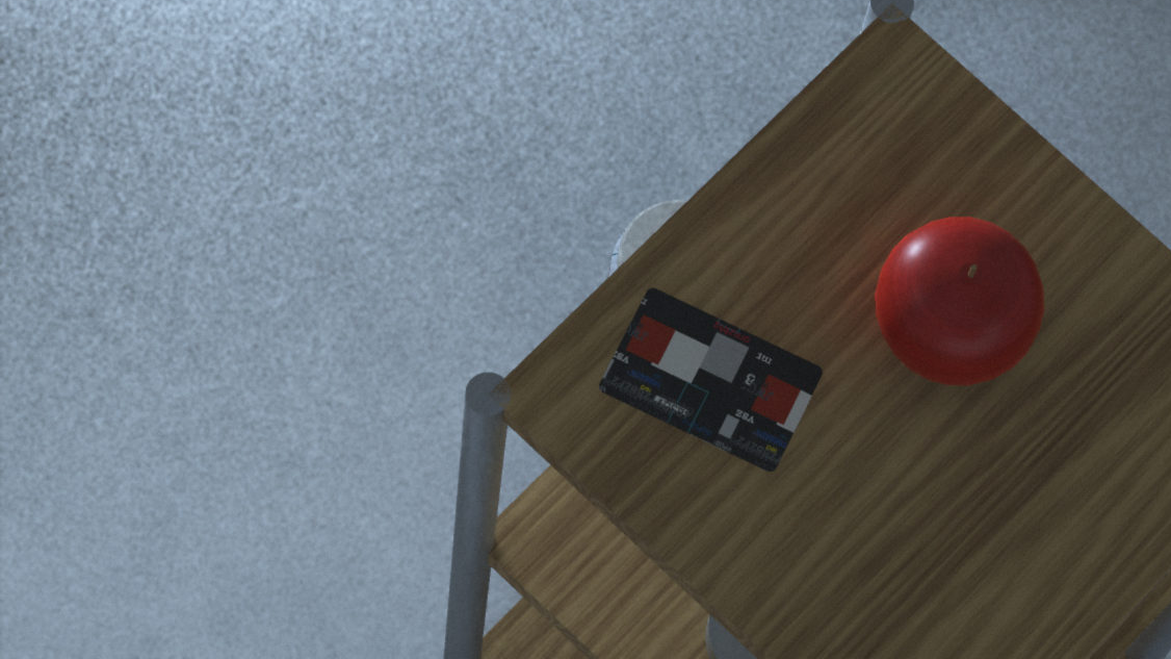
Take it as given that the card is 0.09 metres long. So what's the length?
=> 0.09 metres
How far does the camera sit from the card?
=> 1.87 metres
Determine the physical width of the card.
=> 0.06 metres
